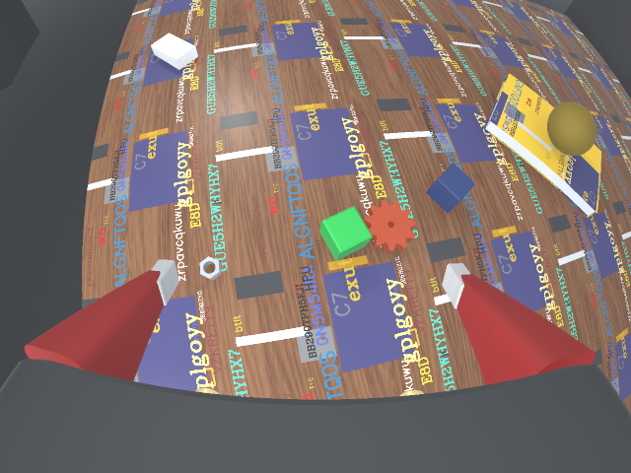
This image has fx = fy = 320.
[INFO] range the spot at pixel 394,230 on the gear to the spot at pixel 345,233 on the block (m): 0.05
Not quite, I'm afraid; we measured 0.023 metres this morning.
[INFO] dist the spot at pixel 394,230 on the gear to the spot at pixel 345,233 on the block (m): 0.023
